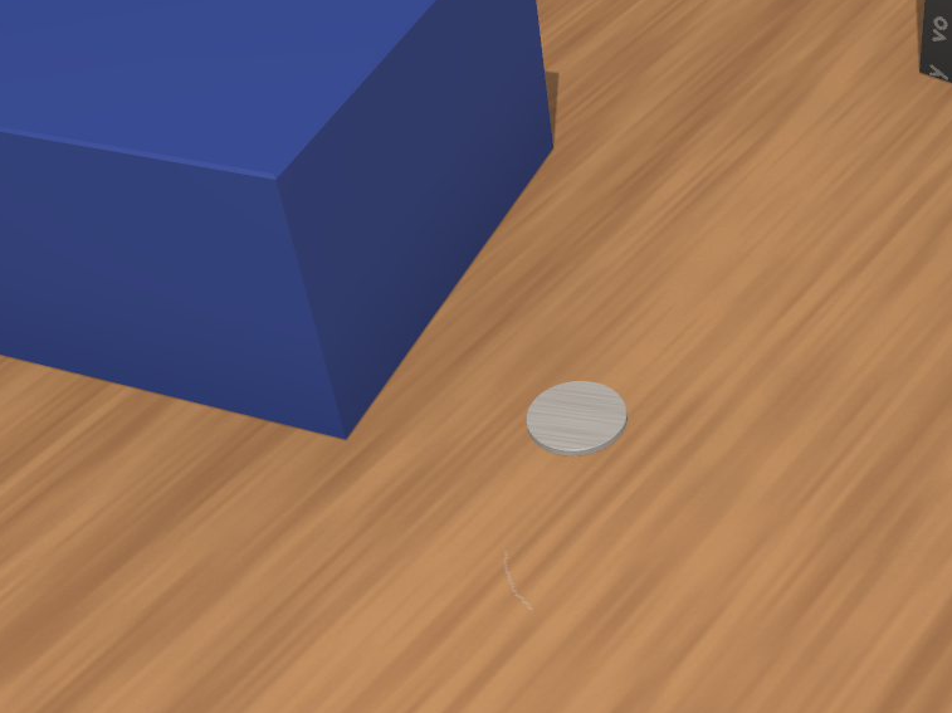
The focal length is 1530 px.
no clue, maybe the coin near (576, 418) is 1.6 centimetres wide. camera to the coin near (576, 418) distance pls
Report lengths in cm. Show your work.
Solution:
Real size ≈ 2.4 cm
Endpoints: (526, 418), (626, 418)
Size in pixels = 626 − 526 = 100 px
Depth = focal length × real size / size in pixels = 1530 × 2.4 / 100 = 36.7 cm
